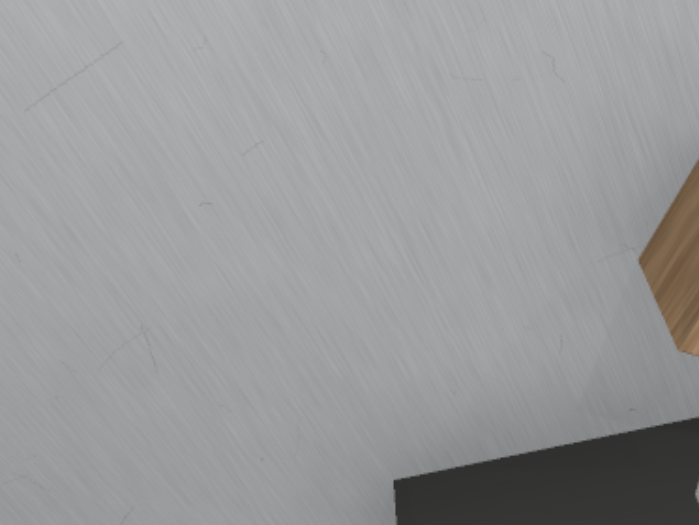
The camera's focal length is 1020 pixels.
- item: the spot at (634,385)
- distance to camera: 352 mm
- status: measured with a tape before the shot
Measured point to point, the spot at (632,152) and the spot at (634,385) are 91 mm apart.
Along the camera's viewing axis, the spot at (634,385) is 352 mm out.
